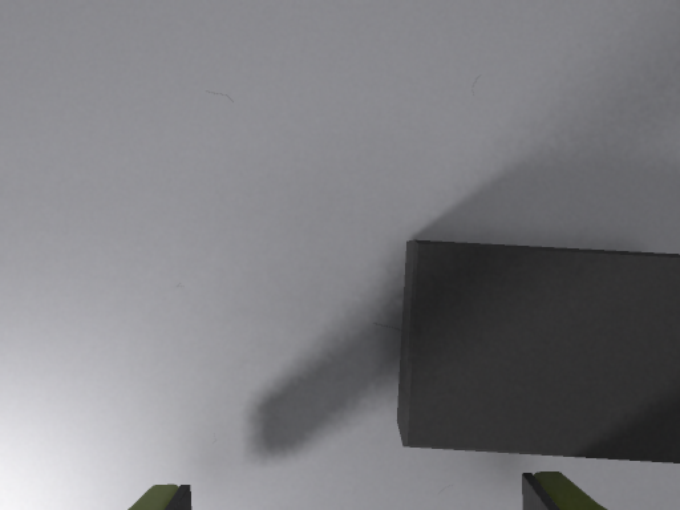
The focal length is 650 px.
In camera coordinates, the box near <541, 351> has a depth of 14 cm.
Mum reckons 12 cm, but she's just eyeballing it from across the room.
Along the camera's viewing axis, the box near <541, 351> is 14 cm out.
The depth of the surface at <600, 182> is 16 cm.
